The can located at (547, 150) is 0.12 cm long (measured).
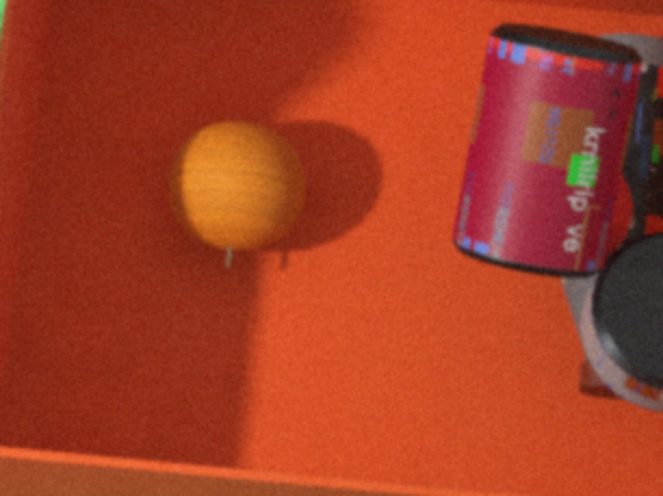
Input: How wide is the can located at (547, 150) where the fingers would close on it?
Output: 0.07 m
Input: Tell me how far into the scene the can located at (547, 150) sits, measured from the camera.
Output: 2.04 m
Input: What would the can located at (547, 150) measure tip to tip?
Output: That 0.12 cm doesn't fit this picture. I'd estimate 0.12 m.
